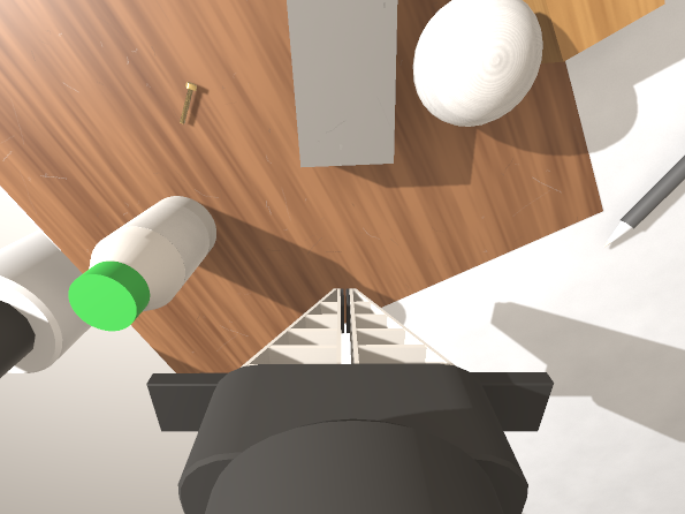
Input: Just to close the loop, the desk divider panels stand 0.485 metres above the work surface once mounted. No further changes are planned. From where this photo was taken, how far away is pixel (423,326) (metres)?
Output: 0.281 metres or so.
